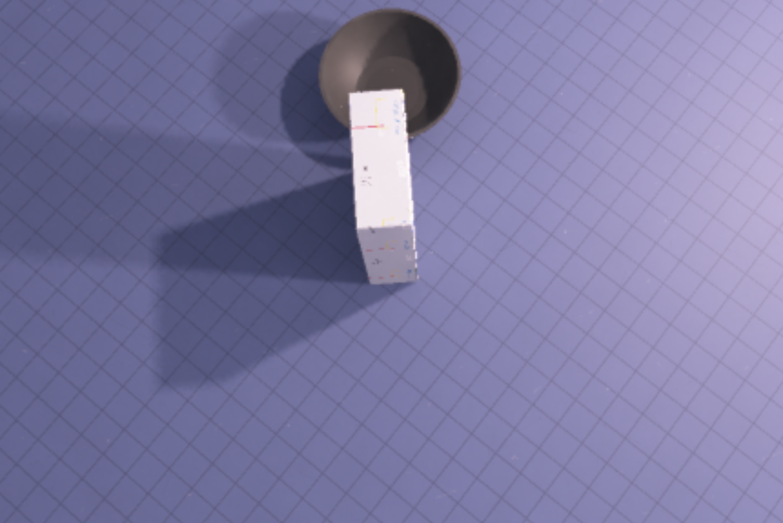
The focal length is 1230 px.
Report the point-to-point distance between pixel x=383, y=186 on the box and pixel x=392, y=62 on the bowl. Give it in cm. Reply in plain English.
Around 23.4 centimeters.
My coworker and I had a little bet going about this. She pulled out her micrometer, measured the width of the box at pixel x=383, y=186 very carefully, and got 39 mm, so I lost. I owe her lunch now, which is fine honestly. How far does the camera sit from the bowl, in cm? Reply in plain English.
It's 105.7 centimeters away.
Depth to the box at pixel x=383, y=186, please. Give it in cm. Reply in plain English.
That's 84.7 centimeters.
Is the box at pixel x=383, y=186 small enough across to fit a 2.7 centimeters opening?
No.
